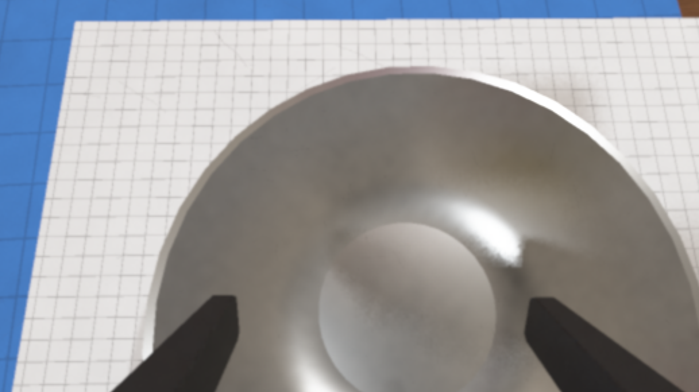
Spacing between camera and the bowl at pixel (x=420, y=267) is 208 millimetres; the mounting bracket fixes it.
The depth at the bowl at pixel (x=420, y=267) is 208 millimetres.
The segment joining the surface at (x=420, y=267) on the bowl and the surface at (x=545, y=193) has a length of 76 millimetres.
